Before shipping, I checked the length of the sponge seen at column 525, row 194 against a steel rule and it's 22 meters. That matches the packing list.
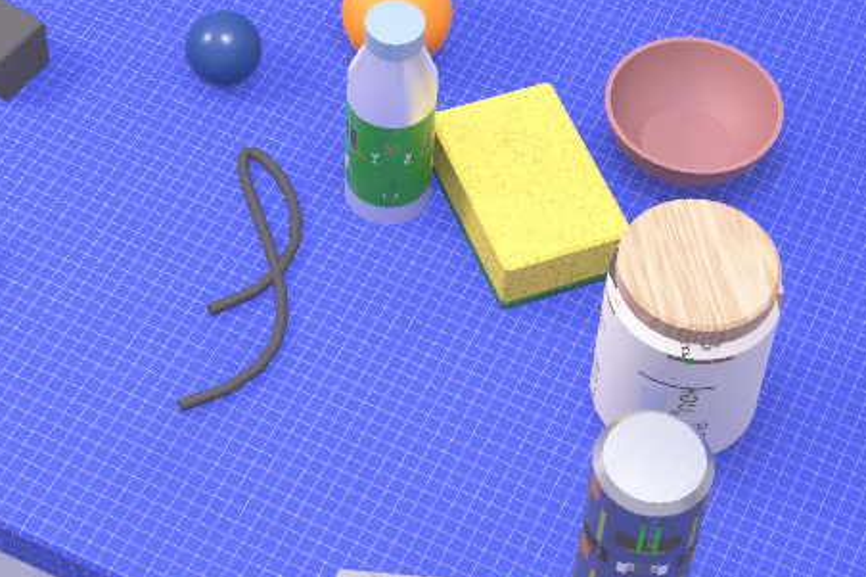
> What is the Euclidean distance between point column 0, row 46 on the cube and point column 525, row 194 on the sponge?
0.3 meters
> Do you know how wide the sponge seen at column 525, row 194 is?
0.08 meters
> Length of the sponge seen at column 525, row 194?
22 meters can't be right. It looks like about 0.12 meters.
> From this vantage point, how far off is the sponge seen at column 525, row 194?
1.24 meters
